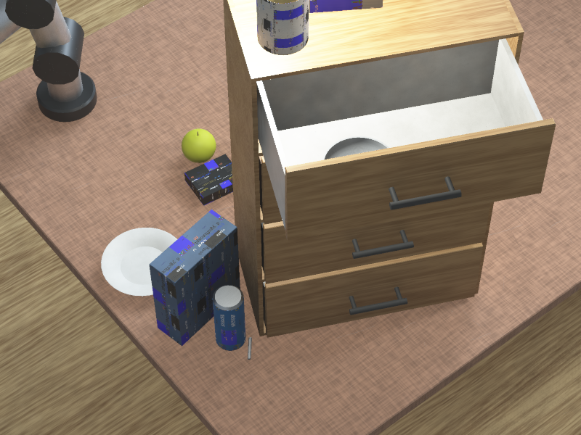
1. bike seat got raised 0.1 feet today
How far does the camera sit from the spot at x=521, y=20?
roughly 10 feet
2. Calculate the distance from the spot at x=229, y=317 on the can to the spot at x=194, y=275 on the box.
roughly 0.3 feet
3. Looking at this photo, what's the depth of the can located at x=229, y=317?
roughly 8.1 feet
